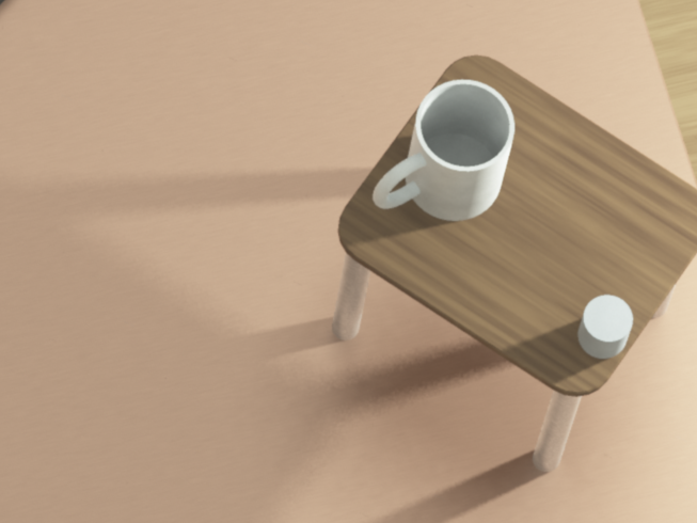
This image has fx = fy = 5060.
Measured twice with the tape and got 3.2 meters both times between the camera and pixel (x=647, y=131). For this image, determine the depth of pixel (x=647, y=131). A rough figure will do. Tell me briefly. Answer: That's 3.2 meters.
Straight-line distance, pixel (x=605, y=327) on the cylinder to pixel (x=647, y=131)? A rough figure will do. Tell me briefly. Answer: It comes to 0.3 meters.
